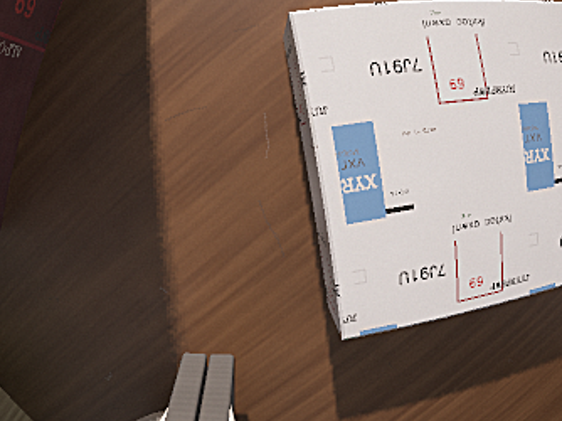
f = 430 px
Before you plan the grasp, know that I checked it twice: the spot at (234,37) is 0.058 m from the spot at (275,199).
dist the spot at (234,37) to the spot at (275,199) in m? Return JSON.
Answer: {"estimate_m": 0.058}
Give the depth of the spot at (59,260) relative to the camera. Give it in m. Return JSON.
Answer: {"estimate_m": 0.148}
